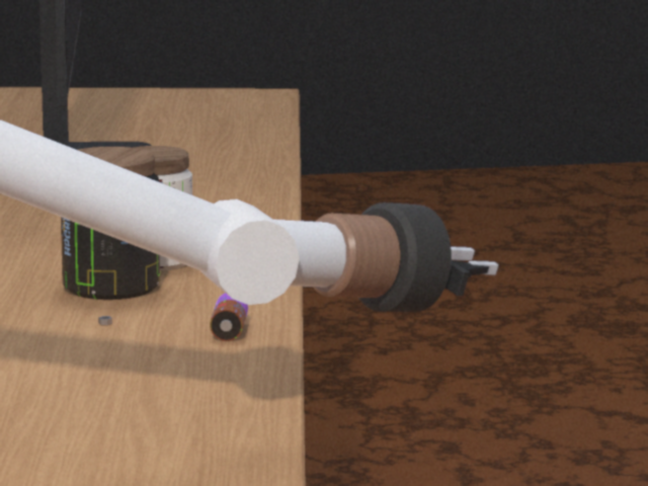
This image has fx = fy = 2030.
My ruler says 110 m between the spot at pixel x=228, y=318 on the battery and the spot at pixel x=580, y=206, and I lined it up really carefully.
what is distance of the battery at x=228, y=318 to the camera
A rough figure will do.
roughly 1.6 m
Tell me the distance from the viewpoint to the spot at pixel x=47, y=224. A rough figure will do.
roughly 1.9 m
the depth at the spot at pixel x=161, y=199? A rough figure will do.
roughly 1.3 m
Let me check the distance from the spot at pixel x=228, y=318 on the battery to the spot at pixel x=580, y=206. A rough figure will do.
110 m can't be right. It looks like about 3.6 m.
